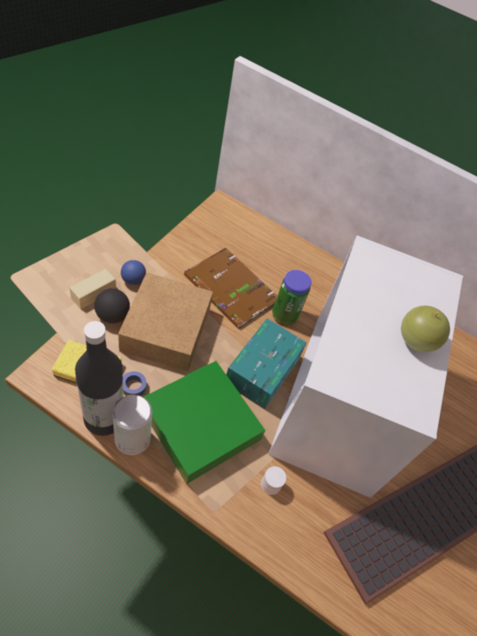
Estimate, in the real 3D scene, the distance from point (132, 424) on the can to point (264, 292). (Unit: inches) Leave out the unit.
19
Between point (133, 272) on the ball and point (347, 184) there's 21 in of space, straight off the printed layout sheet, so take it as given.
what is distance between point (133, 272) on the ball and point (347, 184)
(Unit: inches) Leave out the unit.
21
